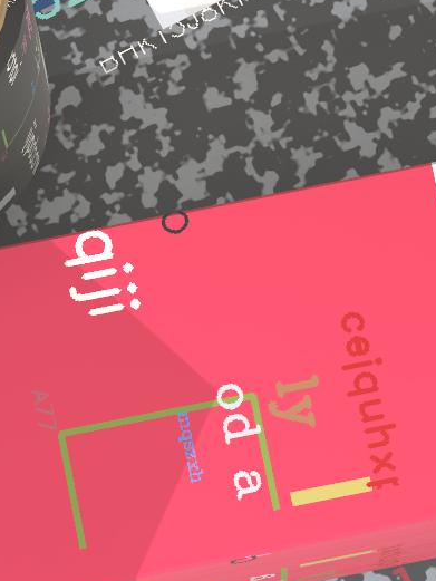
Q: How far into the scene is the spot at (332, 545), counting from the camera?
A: That's 32.2 inches.
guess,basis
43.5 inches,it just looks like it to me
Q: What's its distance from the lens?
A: The depth is 32.2 inches.
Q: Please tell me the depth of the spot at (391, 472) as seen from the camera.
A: The spot at (391, 472) sits about 32 inches away.
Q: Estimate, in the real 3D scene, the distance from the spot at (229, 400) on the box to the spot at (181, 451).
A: roughly 0.7 inches
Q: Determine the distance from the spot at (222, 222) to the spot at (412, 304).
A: Around 2 inches.
